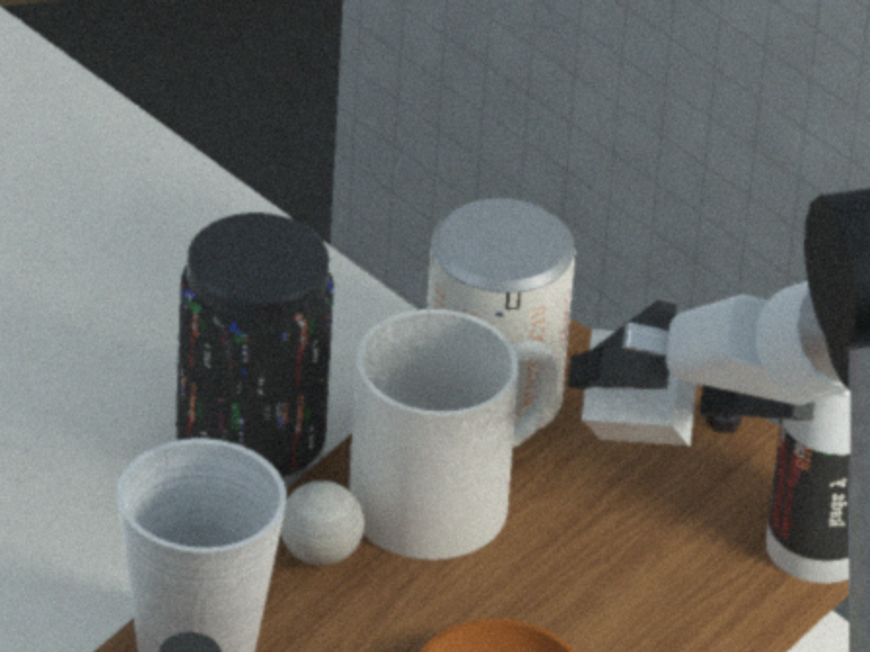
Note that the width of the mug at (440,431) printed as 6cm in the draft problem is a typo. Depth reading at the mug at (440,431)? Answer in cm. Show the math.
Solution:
Physical size ≈ 8.4 cm
Opposite edges: (355, 404), (508, 463)
Apparent size = √((508 - 355)² + (463 - 404)²) = 164 px
Focal length ≈ 6690 px
Distance = focal length × physical size / apparent size = 6690 × 8.4 / 164 = 342.7 cm
